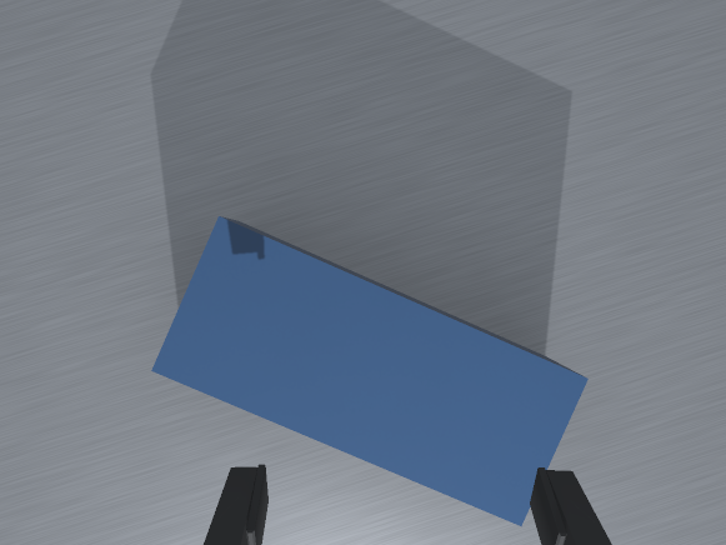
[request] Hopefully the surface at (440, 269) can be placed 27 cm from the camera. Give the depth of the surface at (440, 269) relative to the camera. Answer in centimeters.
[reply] 17.9 centimetres.
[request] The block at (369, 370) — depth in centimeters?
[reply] Estimated at 14.8 centimetres.
